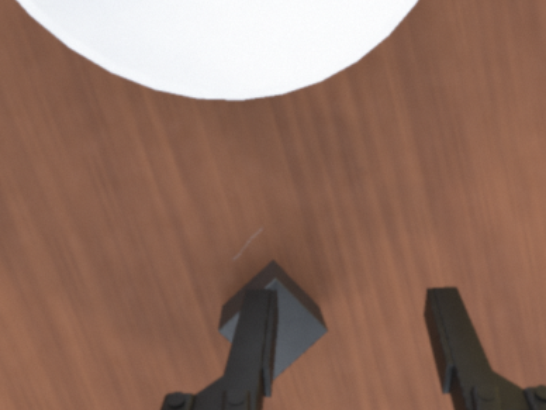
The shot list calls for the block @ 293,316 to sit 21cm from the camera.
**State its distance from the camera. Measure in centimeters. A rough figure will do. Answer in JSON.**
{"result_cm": 20}

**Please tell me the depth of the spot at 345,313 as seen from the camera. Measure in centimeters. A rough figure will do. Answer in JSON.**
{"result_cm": 23}

